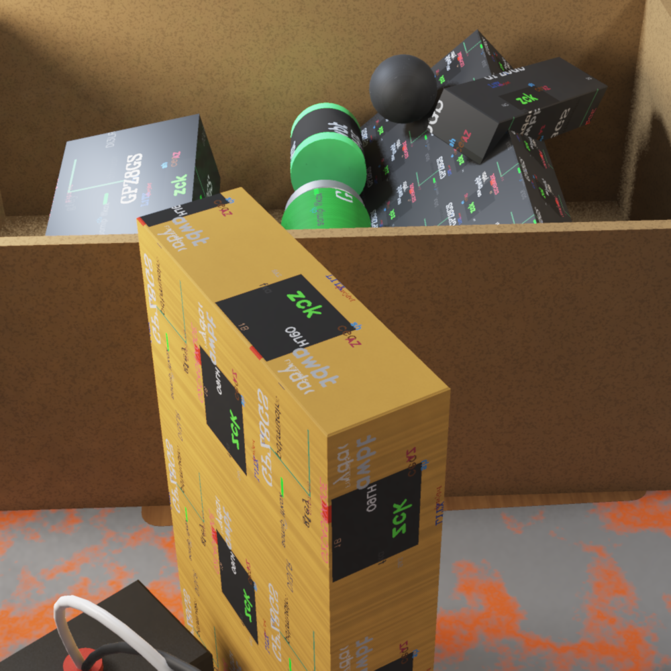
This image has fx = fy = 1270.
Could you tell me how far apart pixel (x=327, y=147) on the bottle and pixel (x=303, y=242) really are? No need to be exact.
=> Roughly 25 centimetres
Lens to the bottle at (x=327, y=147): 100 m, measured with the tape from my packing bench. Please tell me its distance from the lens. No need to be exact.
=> I think there's been a mix-up: it looks like 100 centimetres, not 100 m.
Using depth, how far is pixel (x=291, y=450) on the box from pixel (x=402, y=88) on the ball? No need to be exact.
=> Roughly 55 centimetres
